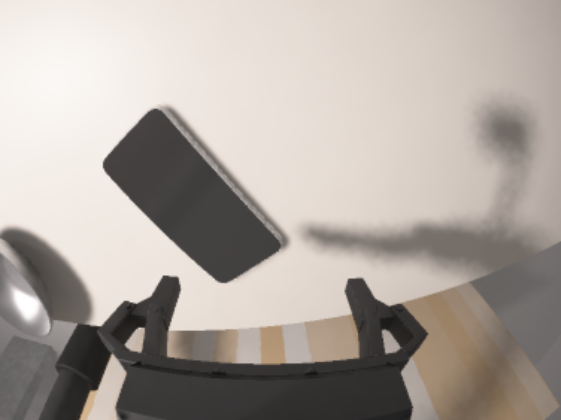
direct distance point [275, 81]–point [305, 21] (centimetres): 5
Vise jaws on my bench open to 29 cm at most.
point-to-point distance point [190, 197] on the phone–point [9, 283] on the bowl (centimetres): 33
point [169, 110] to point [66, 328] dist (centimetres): 190
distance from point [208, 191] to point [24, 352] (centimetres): 246
